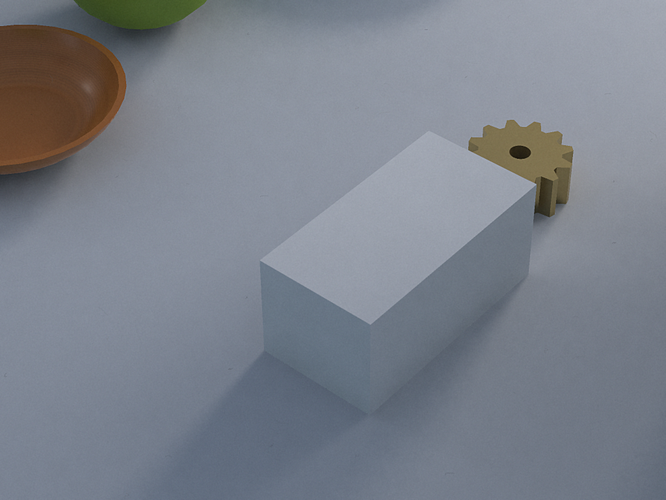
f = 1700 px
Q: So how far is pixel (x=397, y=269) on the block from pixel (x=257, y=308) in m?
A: Approximately 0.07 m
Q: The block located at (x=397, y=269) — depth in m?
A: Approximately 0.566 m
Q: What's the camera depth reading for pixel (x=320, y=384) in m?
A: Approximately 0.585 m
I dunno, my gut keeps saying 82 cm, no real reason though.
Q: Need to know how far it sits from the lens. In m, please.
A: Approximately 0.585 m
